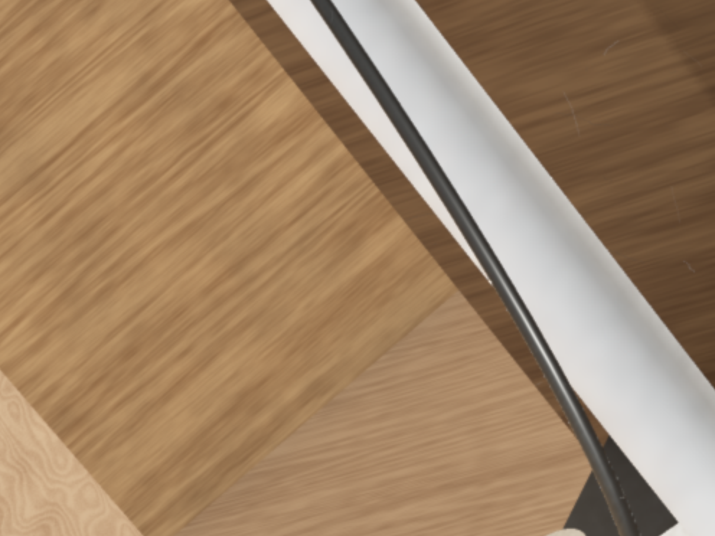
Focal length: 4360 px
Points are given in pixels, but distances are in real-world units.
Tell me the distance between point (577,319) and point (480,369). Around 2098 mm
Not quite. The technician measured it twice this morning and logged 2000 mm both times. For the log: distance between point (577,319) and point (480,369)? 2000 mm
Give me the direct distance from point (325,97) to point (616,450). Around 116 mm
